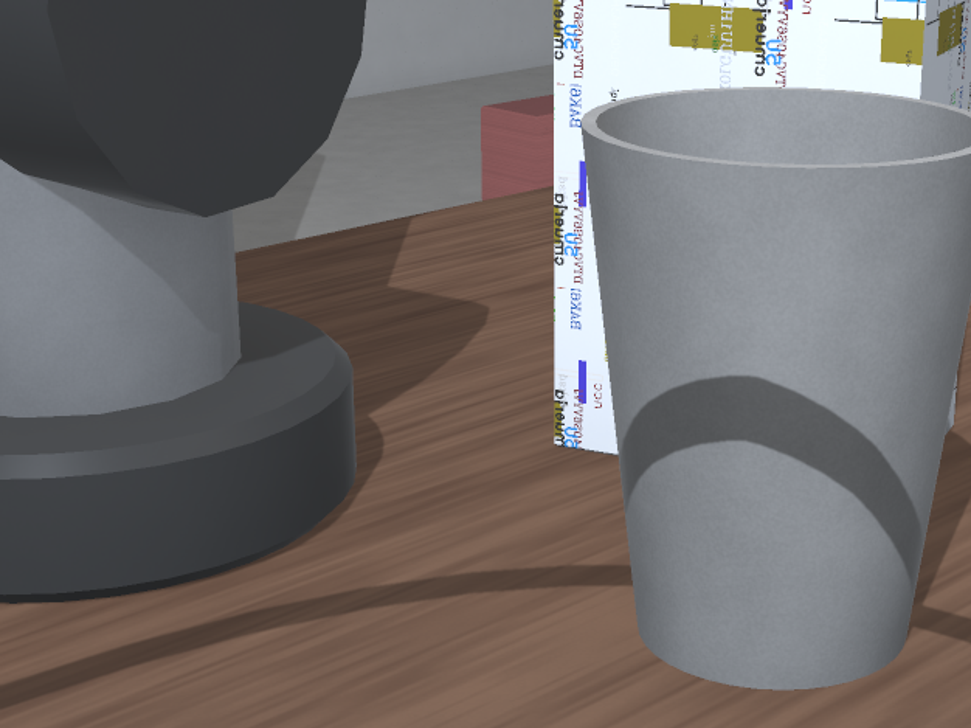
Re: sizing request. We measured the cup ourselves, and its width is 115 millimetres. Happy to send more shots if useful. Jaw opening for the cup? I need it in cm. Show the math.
Real span ≈ 11.5 cm (given)
No estimate is needed, so the answer is 11.5 cm.
